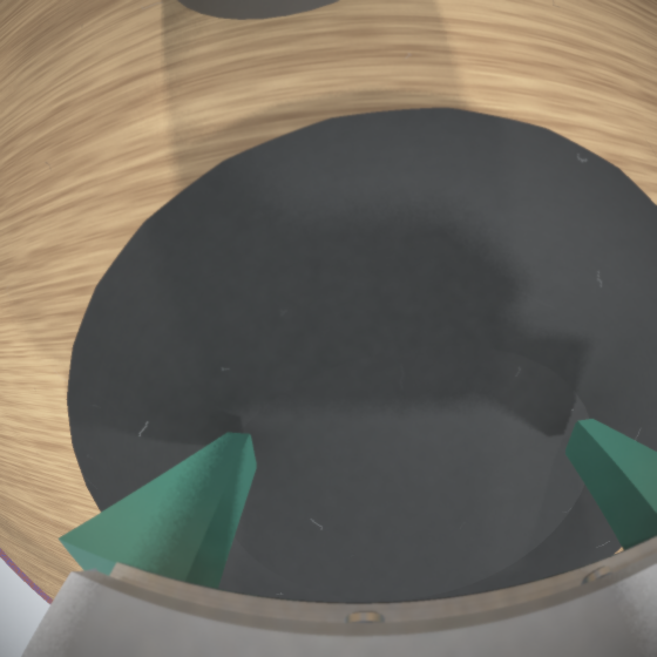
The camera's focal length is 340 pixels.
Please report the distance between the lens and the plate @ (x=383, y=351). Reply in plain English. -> In camera coordinates, the plate @ (x=383, y=351) has a depth of 7.7 centimeters.
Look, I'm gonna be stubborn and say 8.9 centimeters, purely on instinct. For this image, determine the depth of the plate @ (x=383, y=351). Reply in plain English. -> Measured from the camera, the plate @ (x=383, y=351) is 7.7 centimeters away.
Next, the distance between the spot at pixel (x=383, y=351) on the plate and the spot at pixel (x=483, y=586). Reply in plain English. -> The Euclidean distance from the spot at pixel (x=383, y=351) on the plate to the spot at pixel (x=483, y=586) measures 13.5 centimeters.
